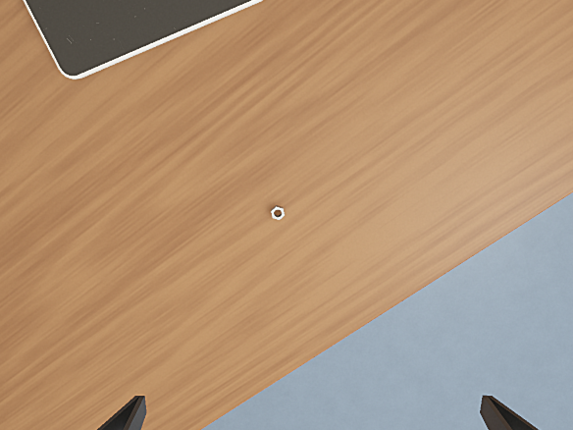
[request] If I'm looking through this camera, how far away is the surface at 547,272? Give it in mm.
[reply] 1421 mm
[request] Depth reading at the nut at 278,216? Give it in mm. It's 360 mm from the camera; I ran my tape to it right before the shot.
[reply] 360 mm
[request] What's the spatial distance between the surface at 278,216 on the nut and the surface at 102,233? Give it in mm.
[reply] 139 mm
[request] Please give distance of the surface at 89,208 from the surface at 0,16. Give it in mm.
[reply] 143 mm
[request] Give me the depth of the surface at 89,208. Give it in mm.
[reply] 355 mm
